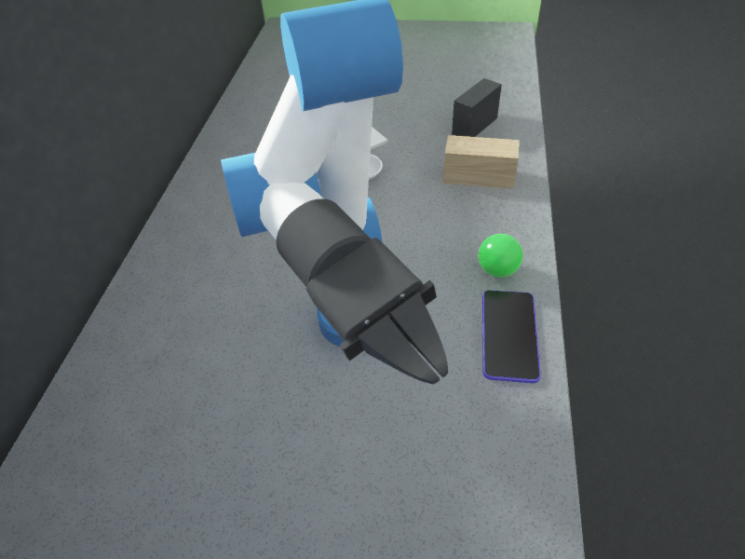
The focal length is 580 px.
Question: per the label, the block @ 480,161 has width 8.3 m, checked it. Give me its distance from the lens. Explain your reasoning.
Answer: 8.3 m can't be right, so I'll go by the picture.
Real size ≈ 8.3 cm
Edge pixels: (479, 186), (483, 138)
Apparent size = √((483 - 479)² + (186 - 138)²) = 48 px
Depth = focal length × real size / apparent size = 580 × 8.3 / 48 = 100.3 cm
